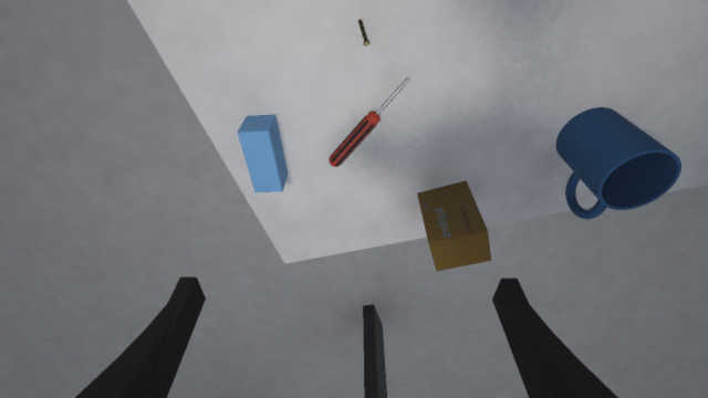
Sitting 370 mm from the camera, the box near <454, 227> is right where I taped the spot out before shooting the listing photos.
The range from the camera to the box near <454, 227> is 370 mm.
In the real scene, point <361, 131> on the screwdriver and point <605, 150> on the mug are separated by 231 mm, point to point.
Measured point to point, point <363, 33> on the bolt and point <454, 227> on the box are 213 mm apart.
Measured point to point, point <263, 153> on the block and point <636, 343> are 2610 mm apart.
